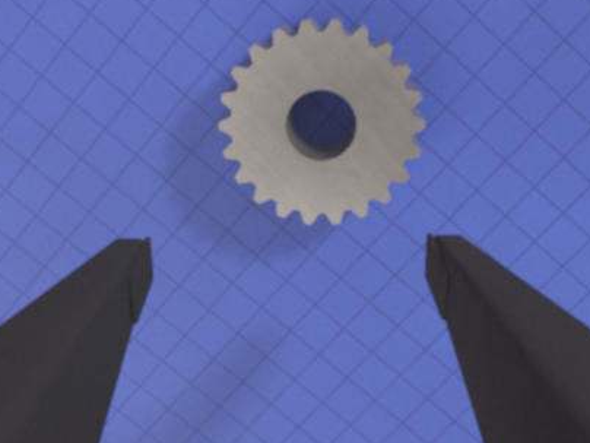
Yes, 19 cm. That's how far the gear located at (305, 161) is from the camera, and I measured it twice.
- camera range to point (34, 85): 20.9 cm
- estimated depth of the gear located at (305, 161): 19 cm
